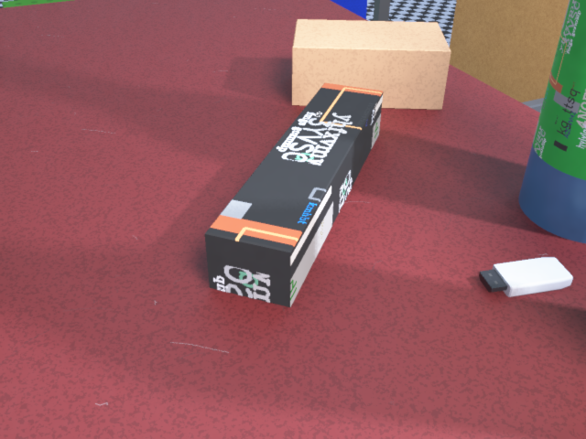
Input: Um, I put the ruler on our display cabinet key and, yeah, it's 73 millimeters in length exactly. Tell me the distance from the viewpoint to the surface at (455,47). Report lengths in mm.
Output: Approx. 2148 millimeters.
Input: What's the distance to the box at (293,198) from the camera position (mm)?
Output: Approx. 327 millimeters.
